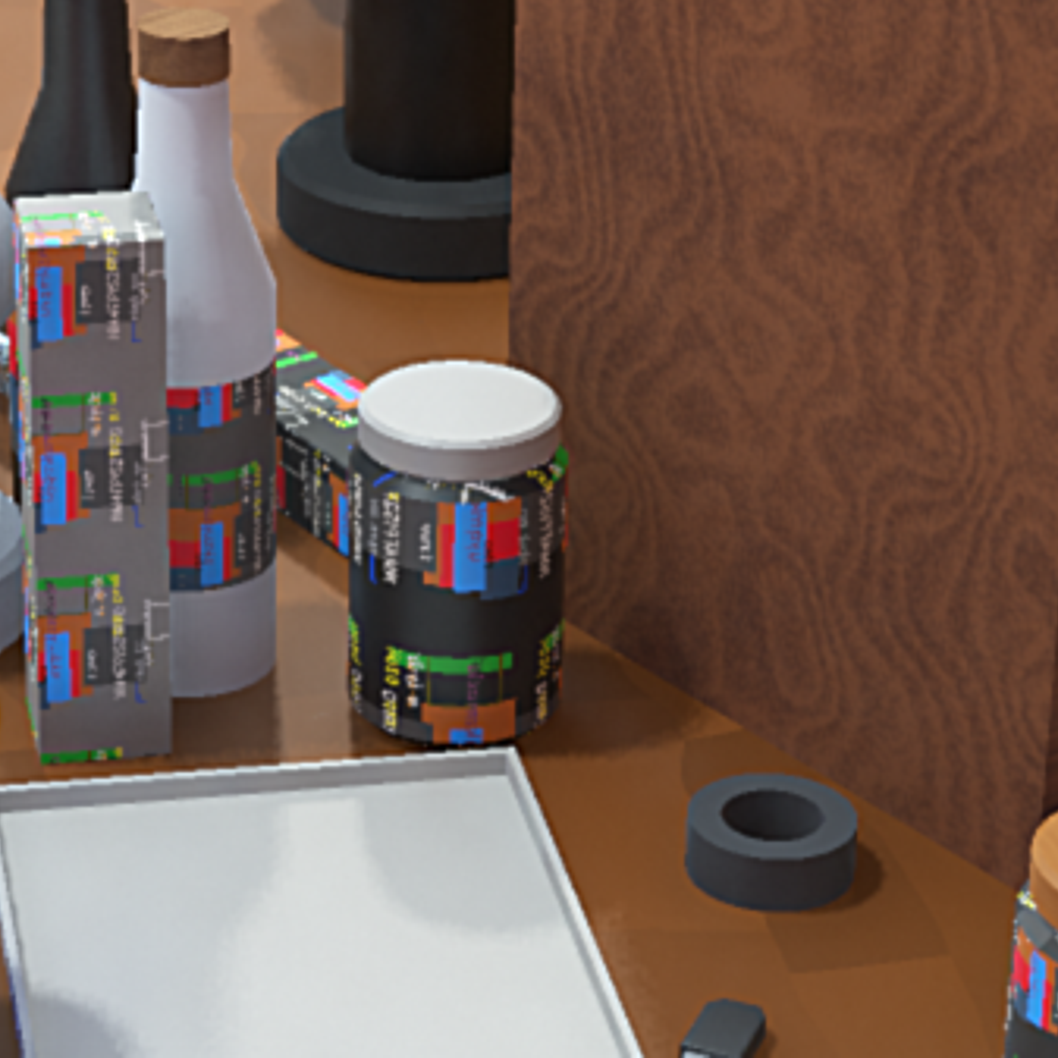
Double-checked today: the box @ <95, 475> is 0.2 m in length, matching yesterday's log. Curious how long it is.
0.2 m
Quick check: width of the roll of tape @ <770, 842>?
0.06 m
